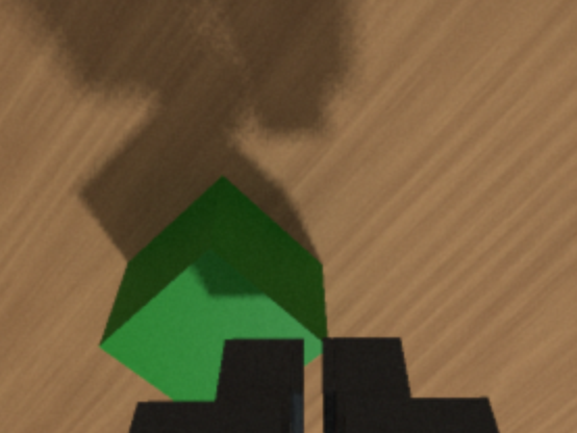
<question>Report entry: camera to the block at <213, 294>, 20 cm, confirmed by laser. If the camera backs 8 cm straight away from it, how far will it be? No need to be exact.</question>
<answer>28 cm</answer>
